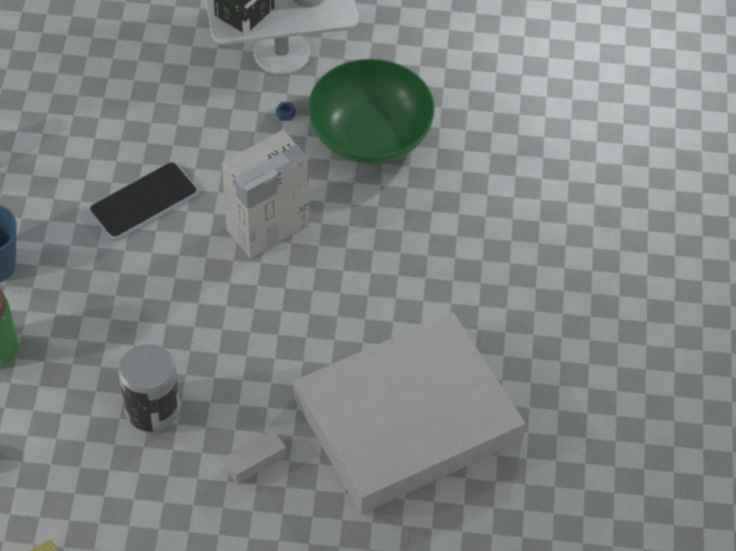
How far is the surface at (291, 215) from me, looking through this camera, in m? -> 2.62
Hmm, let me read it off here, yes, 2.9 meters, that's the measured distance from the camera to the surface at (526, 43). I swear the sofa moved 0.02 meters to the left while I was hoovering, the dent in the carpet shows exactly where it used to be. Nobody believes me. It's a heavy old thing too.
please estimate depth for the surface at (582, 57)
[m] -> 2.89
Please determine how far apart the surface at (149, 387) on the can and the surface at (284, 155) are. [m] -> 0.39
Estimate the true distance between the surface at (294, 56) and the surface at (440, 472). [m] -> 0.75
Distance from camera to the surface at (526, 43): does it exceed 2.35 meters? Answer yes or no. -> Yes
